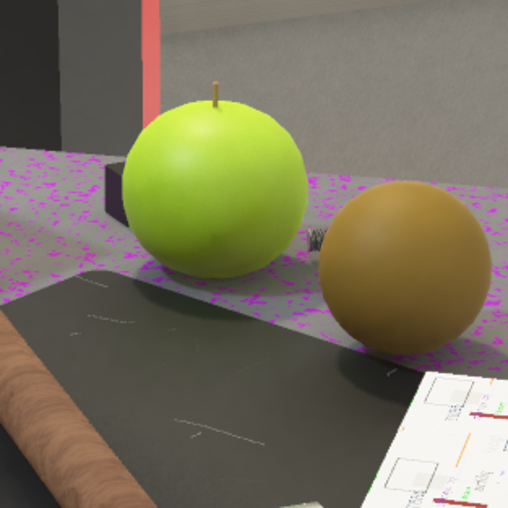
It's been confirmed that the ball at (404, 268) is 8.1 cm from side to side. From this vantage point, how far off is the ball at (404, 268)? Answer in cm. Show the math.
Physical size: about 8.1 cm (as stated)
Edges: (344, 207), (466, 328)
Apparent size = sqrt((466 - 344)^2 + (328 - 207)^2) = 172 px
Focal length: about 2490 px
Depth = focal length * physical size / apparent size = 2490 * 8.1 / 172 = 117.3 cm
